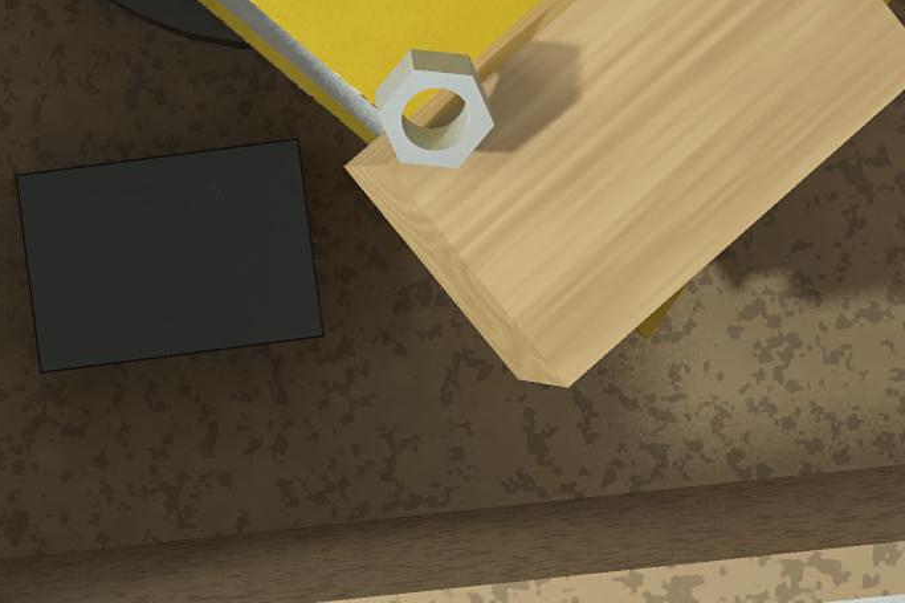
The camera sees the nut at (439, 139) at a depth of 24.9 inches.
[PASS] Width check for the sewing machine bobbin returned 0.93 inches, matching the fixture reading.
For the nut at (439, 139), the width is 0.6 inches.
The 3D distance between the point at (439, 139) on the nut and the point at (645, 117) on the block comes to 1.4 inches.
